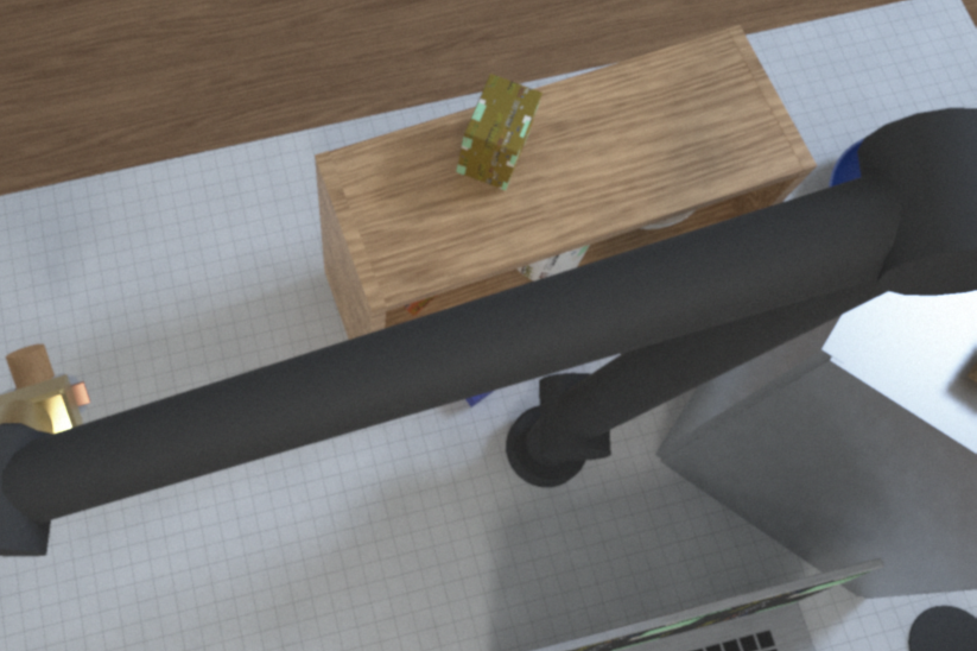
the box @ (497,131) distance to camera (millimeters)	851
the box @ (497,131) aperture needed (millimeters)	49
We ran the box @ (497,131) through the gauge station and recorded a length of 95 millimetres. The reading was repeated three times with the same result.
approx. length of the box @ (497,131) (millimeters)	95
